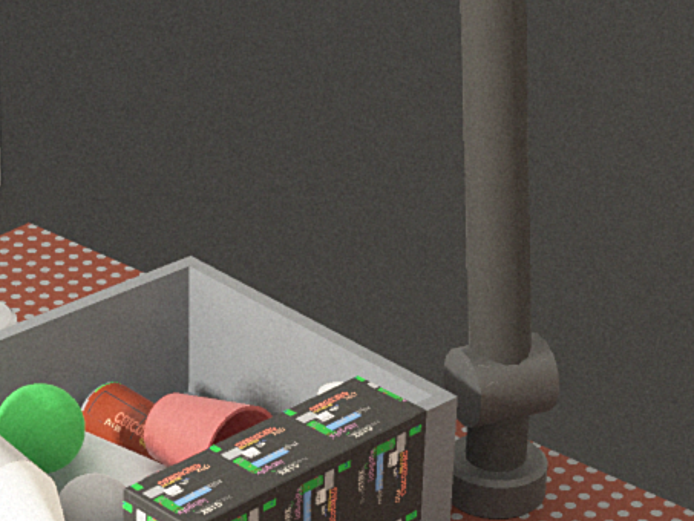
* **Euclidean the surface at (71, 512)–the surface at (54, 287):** 2ft
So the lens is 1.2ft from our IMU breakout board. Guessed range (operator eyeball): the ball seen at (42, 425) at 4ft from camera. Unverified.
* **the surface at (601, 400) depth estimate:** 12ft
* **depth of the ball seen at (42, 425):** 6ft
